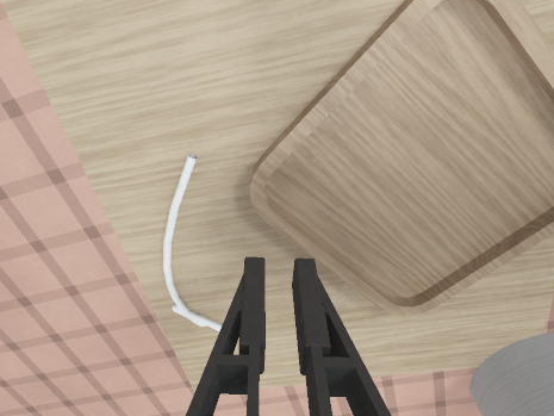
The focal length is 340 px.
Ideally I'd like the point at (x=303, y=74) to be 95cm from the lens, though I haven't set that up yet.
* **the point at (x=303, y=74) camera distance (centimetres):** 15.4
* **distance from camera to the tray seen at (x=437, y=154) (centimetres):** 17.1
